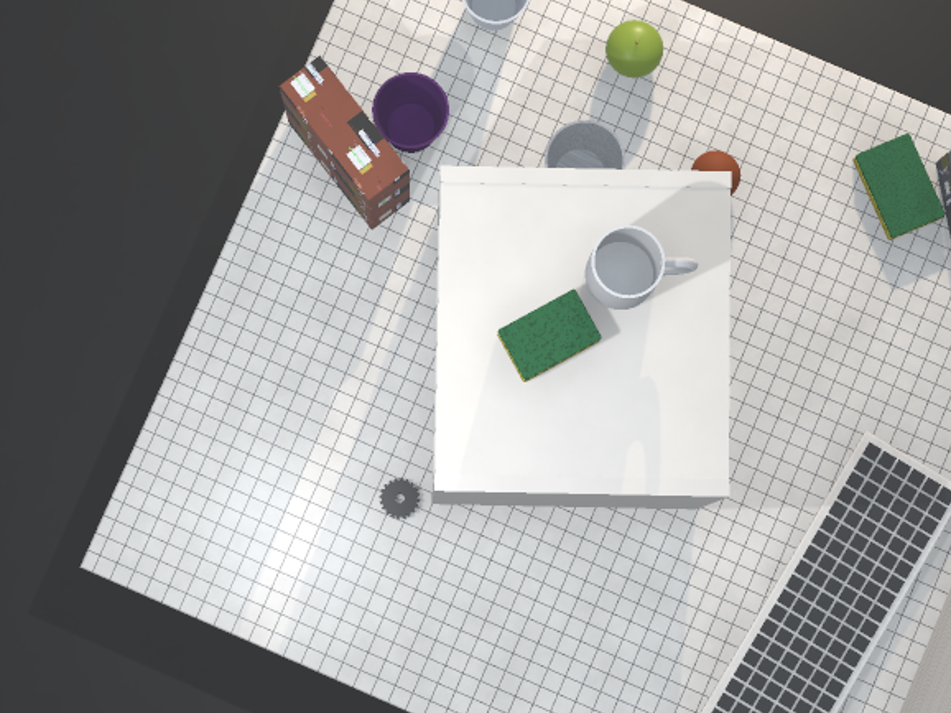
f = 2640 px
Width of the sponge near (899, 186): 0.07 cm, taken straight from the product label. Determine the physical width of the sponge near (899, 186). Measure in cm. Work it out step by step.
0.07 cm can't be right, so I'll go by the picture.
Depth ≈ 297.8 cm
Endpoints: (871, 198), (927, 174)
Span in pixels = √((927 − 871)² + (198 − 174)²) = 61 px
Actual span = depth × span in pixels ÷ focal length = 297.8 × 61 ÷ 2640 = 6.9 cm
